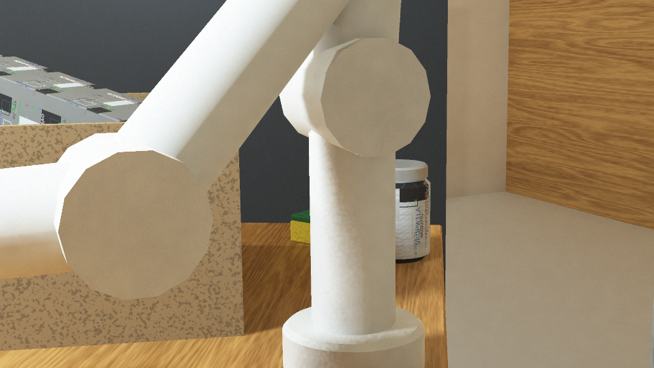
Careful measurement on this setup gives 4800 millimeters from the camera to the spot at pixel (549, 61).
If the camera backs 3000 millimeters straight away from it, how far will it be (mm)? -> It works out to 7800 millimeters.
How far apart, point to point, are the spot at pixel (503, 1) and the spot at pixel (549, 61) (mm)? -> Straight line: 474 millimeters.
